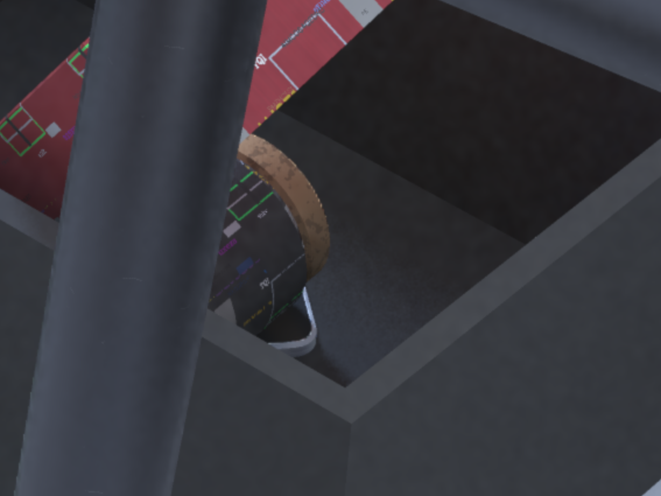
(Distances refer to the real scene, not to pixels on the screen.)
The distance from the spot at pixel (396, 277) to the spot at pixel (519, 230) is 0.06 m.
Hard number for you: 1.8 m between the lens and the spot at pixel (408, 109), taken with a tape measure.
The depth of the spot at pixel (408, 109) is 1.8 m.
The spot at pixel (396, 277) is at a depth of 1.77 m.
